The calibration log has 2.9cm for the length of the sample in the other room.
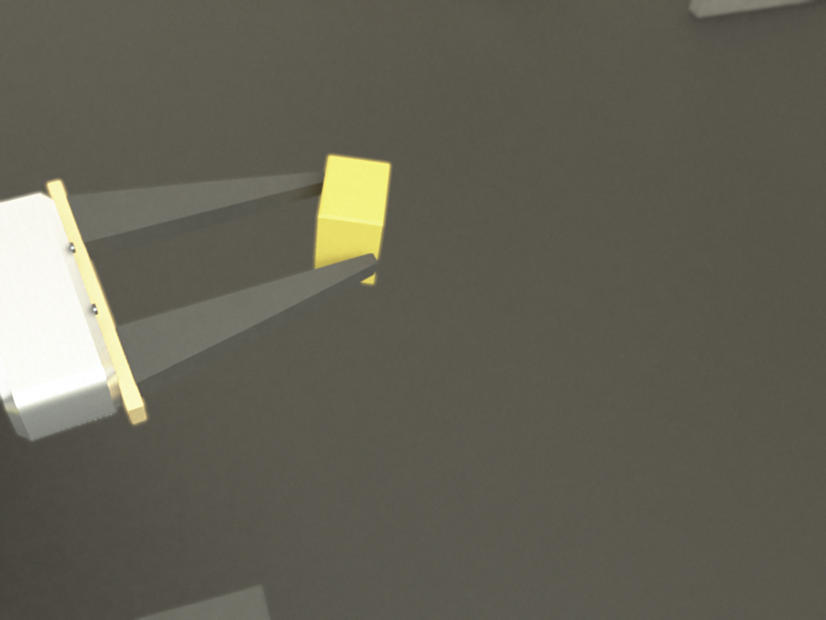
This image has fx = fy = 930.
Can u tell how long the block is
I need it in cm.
4.6cm
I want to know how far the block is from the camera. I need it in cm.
40.8cm
